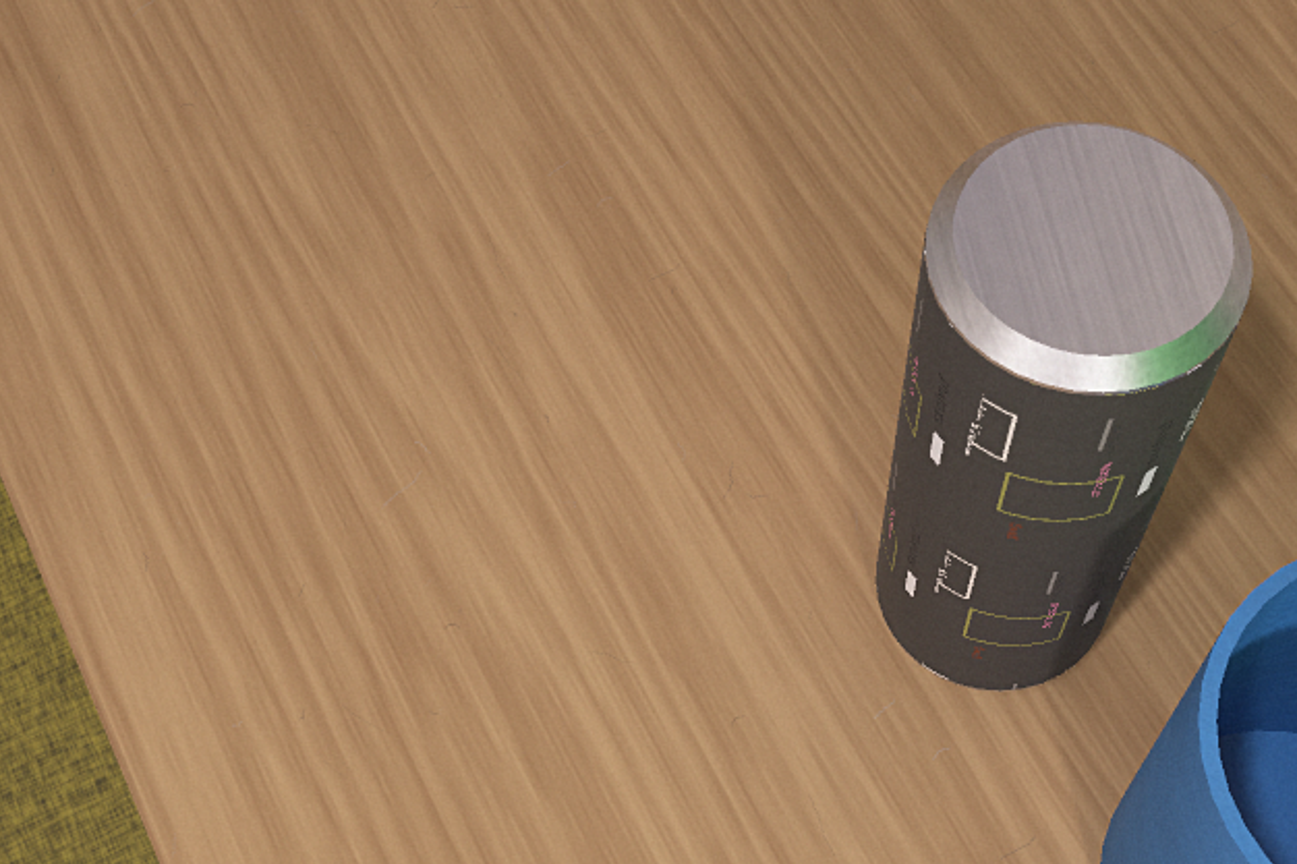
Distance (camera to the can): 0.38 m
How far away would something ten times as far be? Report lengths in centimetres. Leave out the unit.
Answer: 380
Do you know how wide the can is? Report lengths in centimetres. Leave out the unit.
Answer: 6.9
